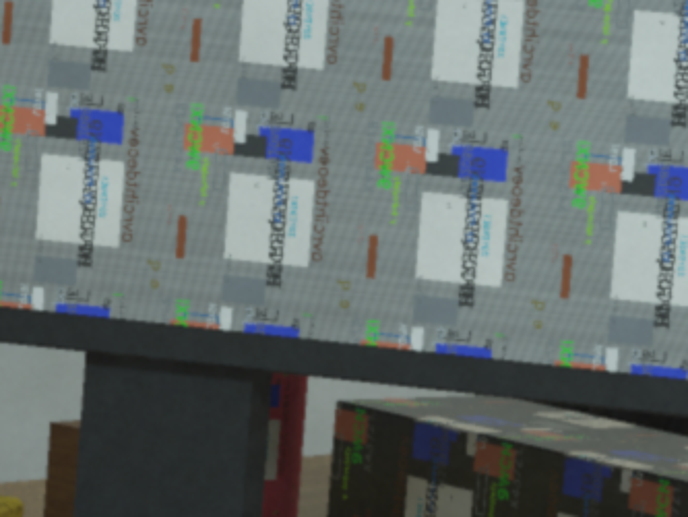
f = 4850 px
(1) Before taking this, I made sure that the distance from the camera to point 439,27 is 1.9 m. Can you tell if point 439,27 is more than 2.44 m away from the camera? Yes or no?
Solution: No.
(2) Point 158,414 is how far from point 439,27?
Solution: Straight line: 0.2 m.
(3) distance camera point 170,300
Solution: It's 1.94 m away.
